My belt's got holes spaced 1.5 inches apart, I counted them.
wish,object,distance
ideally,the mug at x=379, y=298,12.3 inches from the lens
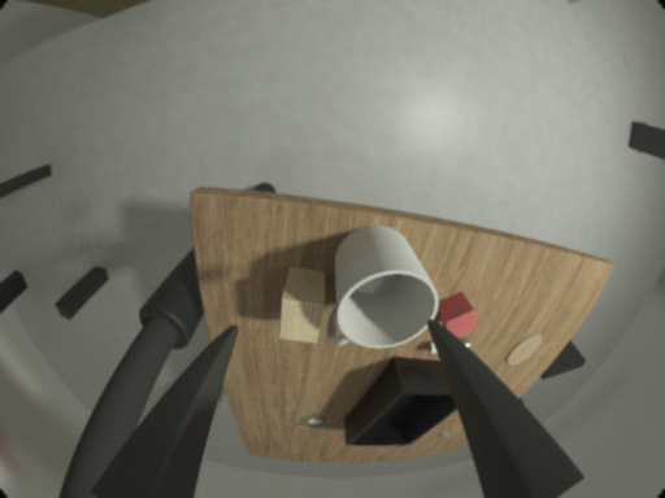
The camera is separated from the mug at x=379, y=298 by 10.9 inches.
